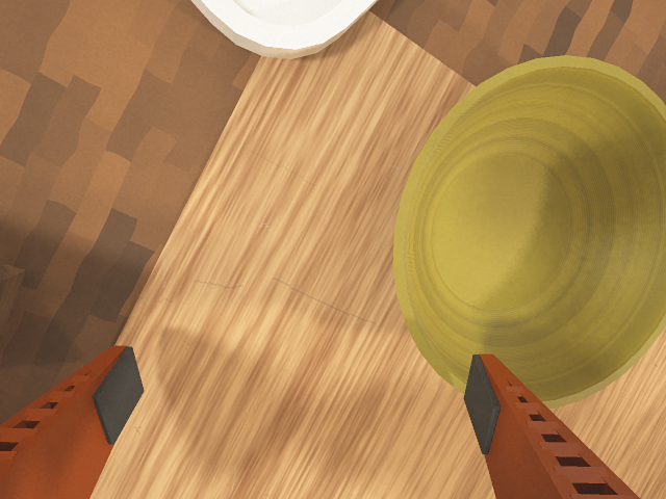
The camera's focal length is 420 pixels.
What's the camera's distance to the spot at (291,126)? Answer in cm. 13.5
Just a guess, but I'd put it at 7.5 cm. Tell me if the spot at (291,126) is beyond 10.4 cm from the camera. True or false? True
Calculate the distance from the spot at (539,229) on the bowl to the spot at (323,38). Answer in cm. 10.5
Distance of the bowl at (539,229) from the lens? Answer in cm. 15.8
